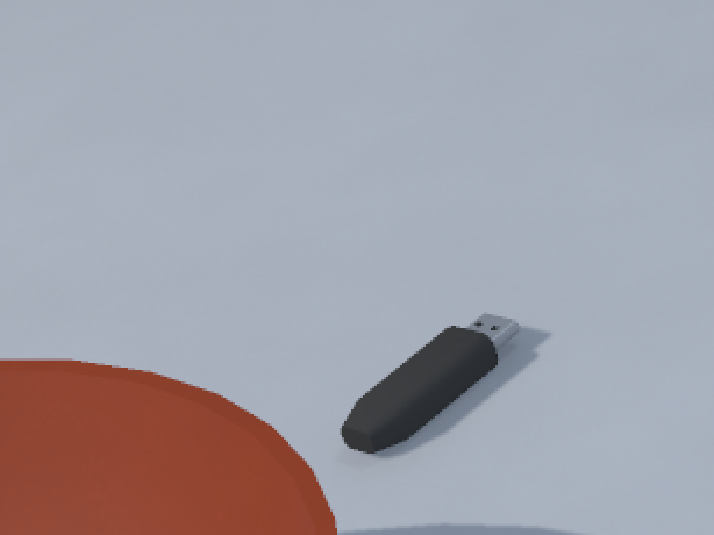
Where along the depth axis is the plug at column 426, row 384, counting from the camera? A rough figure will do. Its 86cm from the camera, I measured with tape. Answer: The plug at column 426, row 384 has a depth from the camera of 86cm.
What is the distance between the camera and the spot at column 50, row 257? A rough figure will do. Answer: The spot at column 50, row 257 sits 95cm from the camera.
